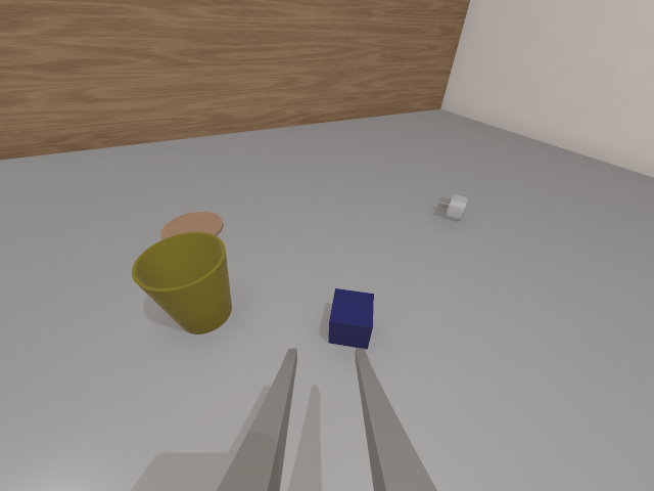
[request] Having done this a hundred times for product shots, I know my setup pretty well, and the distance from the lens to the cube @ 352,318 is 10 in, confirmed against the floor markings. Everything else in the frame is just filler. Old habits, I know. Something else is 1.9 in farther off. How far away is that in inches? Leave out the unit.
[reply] 11.9
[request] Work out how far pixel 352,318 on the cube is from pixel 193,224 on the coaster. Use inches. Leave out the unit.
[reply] 12.6
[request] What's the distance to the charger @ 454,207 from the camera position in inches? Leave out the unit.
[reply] 17.4
